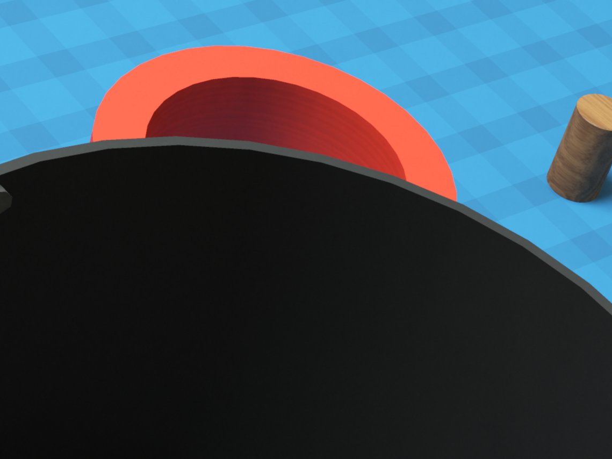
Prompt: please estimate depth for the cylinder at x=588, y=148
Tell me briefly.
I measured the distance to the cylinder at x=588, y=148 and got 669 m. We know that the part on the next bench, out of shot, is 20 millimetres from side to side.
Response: 669 m can't be right. It looks like about 669 millimetres.

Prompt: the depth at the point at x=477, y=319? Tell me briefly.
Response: Looks like 491 millimetres.

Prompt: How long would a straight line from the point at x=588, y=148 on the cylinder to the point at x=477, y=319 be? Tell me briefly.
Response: ~191 millimetres

